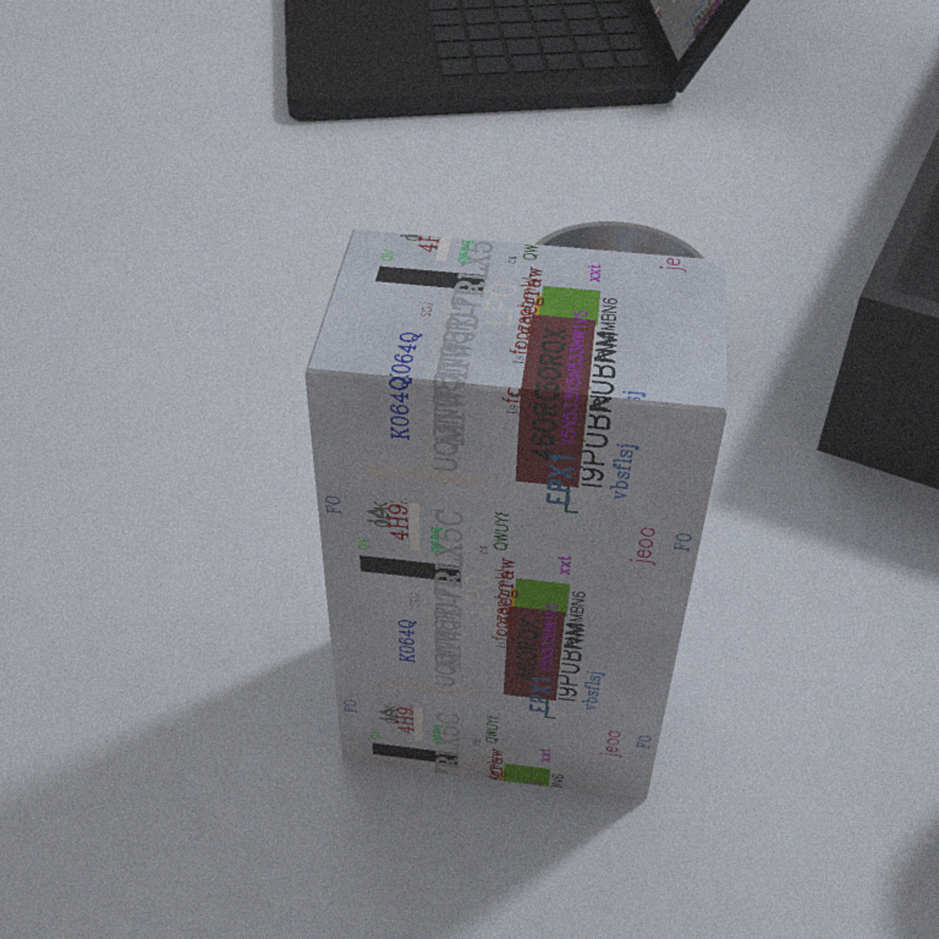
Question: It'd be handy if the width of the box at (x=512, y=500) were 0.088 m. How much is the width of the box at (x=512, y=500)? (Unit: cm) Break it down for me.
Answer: Depth ≈ 32.1 cm
Endpoints: (317, 498), (702, 531)
Span in the image = √((702 - 317)² + (531 - 498)²) = 386 px
Focal length ≈ 1310 px
True span = depth · span in the image / focal length = 32.1 · 386 / 1310 = 9.5 cm
